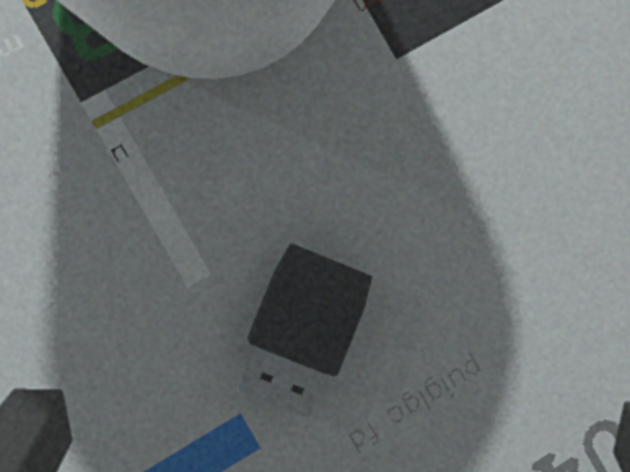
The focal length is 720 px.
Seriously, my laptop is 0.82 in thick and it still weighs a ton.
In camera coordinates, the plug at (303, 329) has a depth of 5 in.
